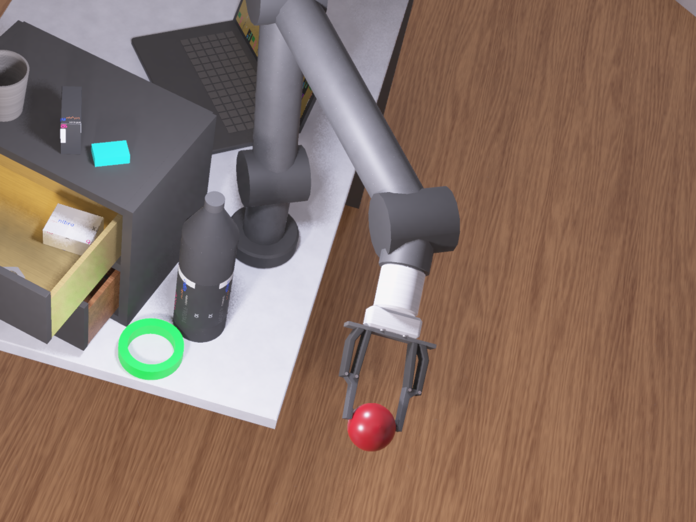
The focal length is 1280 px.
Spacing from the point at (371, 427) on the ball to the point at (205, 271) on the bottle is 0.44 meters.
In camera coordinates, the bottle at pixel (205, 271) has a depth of 2.16 meters.
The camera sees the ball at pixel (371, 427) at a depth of 1.91 meters.
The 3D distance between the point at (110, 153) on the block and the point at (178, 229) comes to 0.26 meters.
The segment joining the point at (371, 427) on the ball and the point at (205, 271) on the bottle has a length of 0.44 meters.
